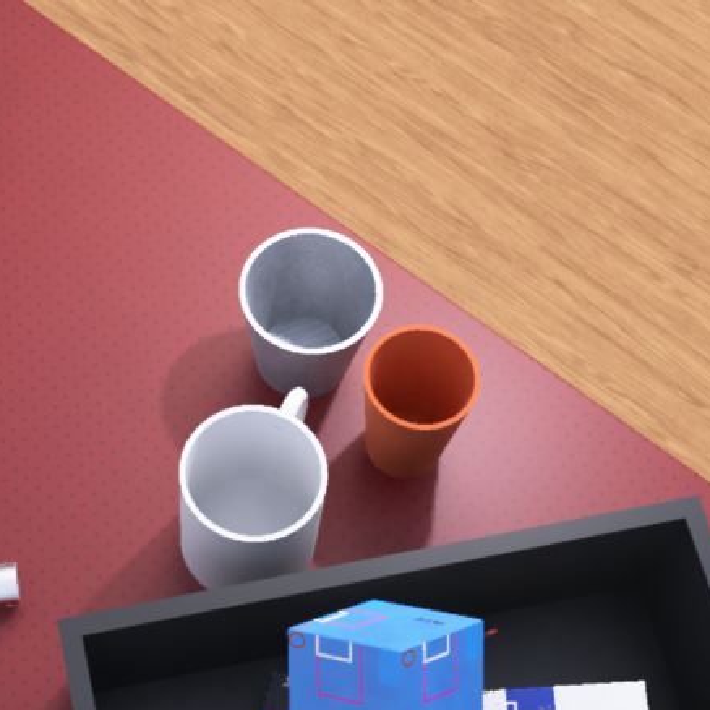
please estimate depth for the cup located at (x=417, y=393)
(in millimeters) 1148 mm
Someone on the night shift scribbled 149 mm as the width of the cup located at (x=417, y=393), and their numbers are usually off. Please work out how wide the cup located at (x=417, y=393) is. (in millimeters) 71 mm
